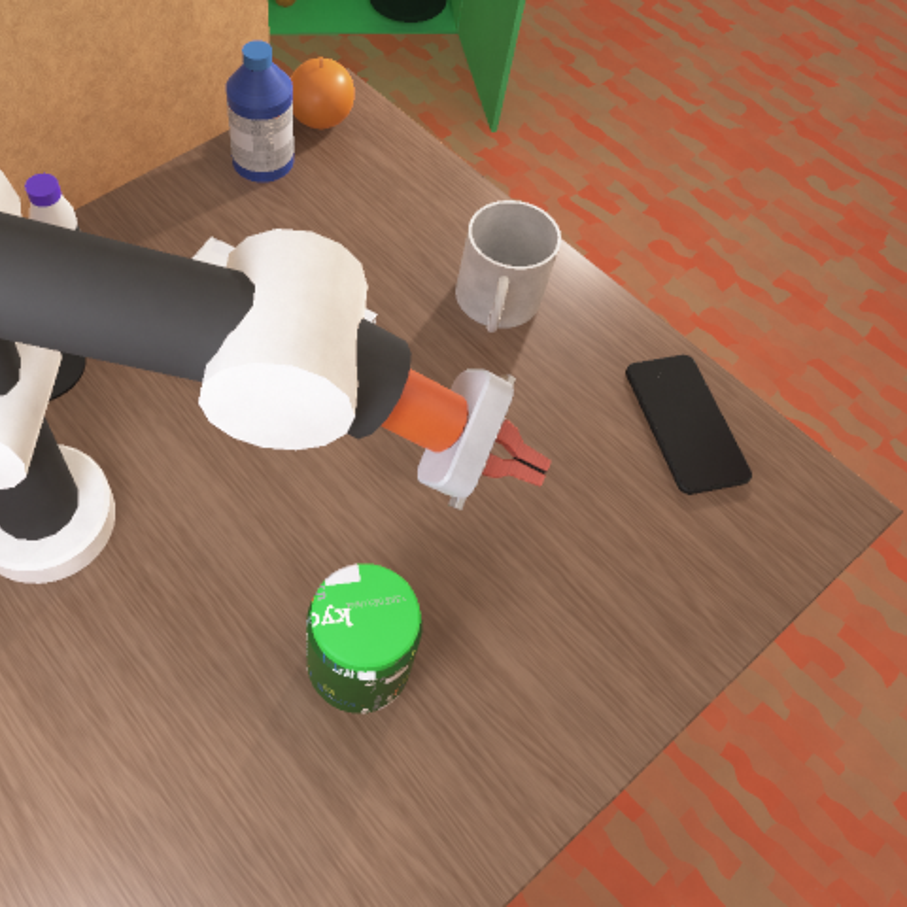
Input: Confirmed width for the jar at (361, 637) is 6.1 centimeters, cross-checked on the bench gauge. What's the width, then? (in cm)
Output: 6.1
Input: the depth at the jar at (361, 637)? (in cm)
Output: 48
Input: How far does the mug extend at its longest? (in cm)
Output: 9.2
